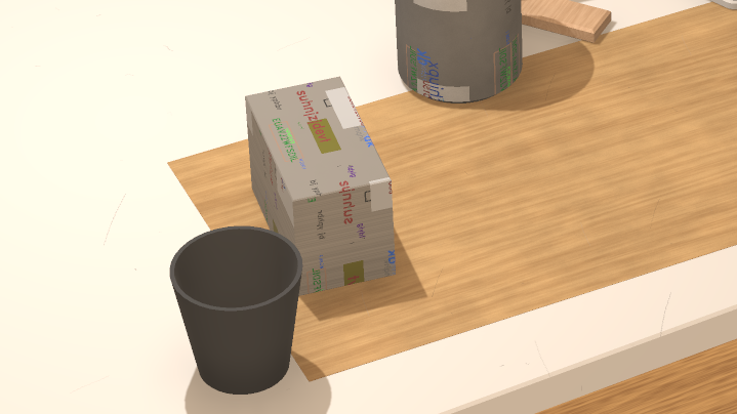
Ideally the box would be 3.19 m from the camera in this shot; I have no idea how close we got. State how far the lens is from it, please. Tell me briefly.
Looks like 2.29 m.
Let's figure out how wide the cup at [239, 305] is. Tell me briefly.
About 0.08 m.
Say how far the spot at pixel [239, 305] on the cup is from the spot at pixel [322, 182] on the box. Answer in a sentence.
That's roughly 0.1 m.
